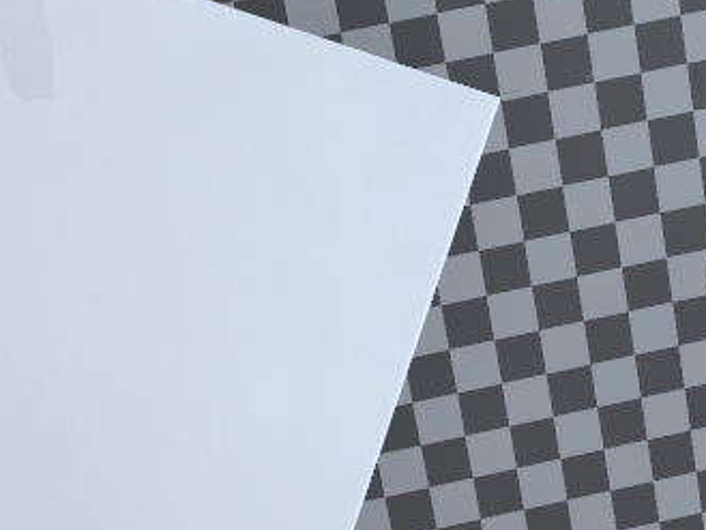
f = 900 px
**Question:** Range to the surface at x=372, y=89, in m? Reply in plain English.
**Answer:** Close to 0.13 meters.

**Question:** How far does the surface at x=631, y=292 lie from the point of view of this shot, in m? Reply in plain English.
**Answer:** Approximately 0.2 meters.

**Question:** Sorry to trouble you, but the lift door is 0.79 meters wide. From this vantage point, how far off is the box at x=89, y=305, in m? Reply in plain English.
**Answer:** The depth is 0.13 meters.

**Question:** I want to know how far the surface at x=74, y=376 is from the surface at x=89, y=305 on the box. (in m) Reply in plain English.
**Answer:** It's about 0.01 meters.

